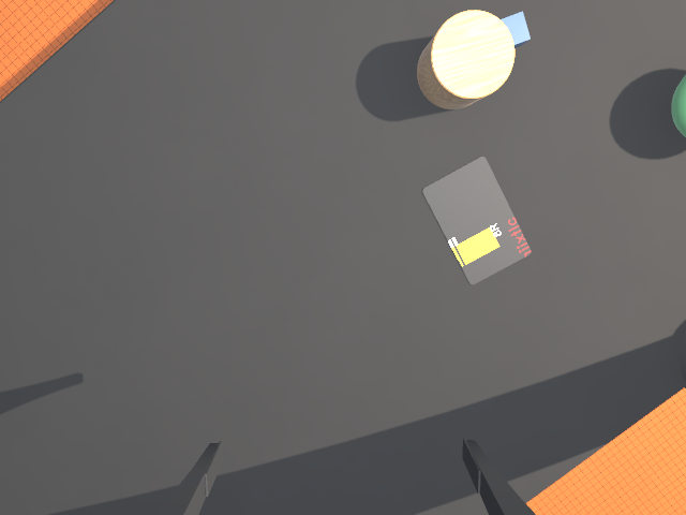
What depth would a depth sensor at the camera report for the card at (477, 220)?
approx. 0.39 m
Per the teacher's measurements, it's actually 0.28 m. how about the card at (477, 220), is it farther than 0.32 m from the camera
no
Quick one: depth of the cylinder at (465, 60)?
approx. 0.231 m
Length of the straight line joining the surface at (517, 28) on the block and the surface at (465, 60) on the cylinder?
approx. 0.045 m
